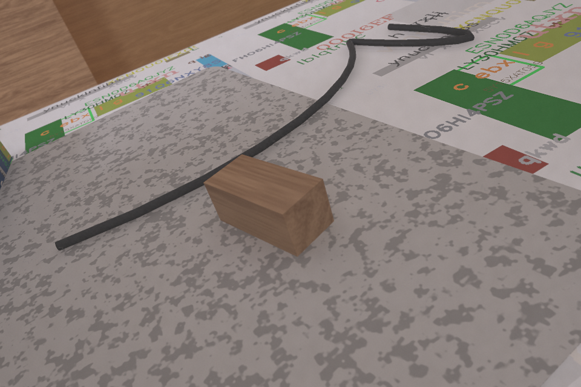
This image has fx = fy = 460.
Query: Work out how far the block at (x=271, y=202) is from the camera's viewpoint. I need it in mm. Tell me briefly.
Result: Approximately 183 millimetres.
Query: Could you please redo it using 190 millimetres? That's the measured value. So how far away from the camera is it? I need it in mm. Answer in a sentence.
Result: The camera is 190 millimetres from the block at (x=271, y=202).
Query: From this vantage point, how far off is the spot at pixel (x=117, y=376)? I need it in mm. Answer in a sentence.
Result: The depth is 169 millimetres.
